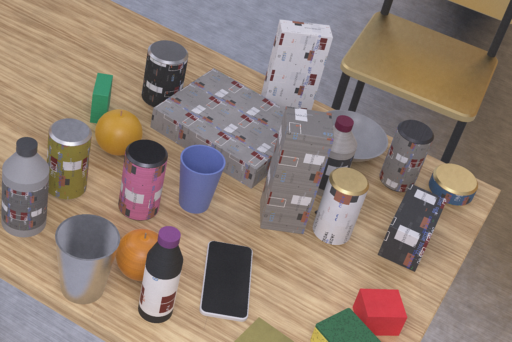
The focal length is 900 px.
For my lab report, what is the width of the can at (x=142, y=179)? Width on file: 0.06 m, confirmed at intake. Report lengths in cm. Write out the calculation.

Actual span = 6.0 cm (given)
Answer: 6.0 cm
